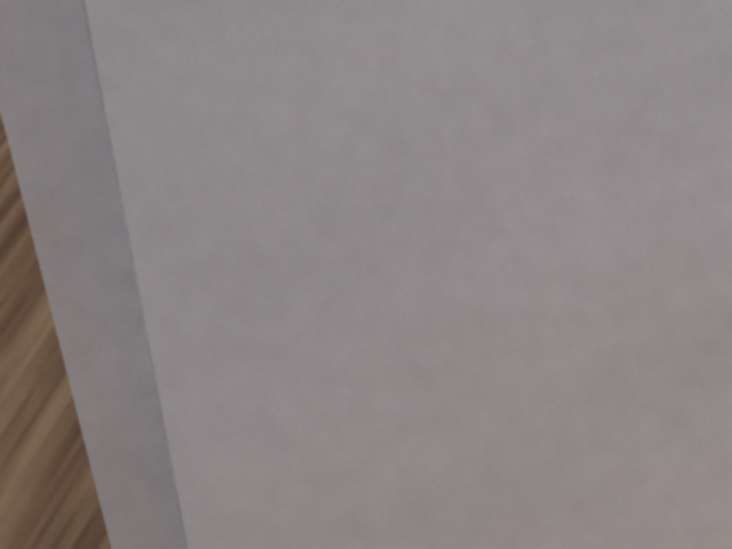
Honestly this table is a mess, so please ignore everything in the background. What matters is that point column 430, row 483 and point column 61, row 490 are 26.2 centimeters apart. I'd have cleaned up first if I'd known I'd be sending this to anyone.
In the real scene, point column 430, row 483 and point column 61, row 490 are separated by 26.2 centimeters, point to point.
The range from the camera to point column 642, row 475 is 46.4 centimeters.
